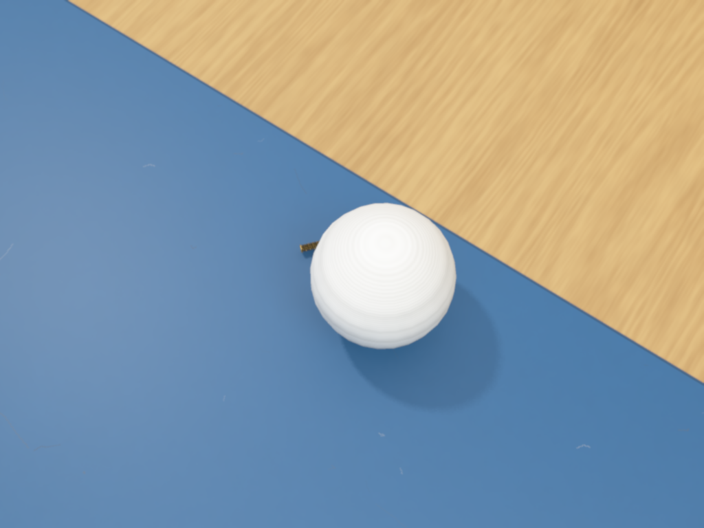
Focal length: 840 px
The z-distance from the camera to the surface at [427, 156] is 128cm.
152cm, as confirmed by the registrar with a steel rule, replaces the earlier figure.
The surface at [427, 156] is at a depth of 152cm.
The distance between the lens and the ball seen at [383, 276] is 27cm.
